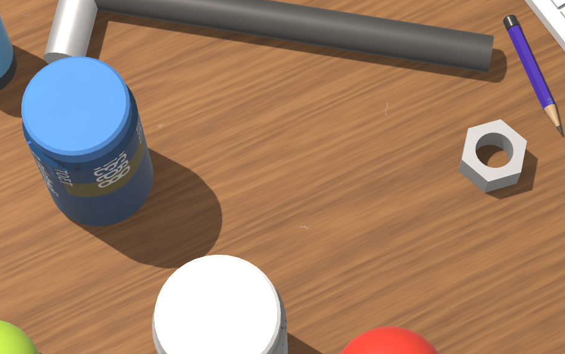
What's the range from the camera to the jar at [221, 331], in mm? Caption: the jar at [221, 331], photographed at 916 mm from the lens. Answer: 916
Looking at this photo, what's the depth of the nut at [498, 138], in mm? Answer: 1089
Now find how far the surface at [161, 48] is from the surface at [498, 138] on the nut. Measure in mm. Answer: 267
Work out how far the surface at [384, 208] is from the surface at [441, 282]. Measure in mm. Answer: 70
